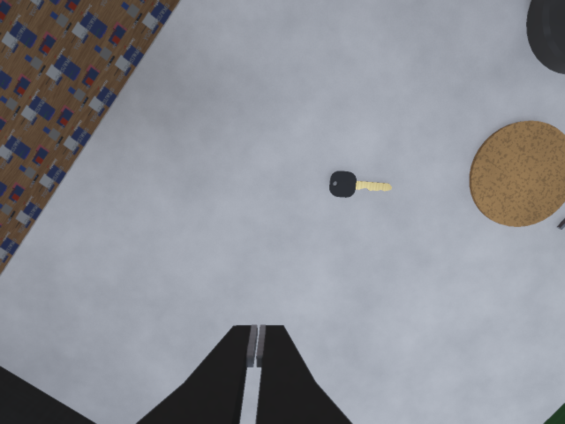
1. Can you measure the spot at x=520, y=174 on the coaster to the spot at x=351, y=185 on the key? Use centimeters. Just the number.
15.2
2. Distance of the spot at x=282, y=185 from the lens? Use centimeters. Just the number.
30.2
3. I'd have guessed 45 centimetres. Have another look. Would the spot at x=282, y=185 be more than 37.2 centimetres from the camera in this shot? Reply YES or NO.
NO
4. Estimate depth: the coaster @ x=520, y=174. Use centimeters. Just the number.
30
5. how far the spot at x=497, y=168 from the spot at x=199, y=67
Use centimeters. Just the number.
27.6
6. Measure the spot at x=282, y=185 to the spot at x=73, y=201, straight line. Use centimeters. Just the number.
18.9
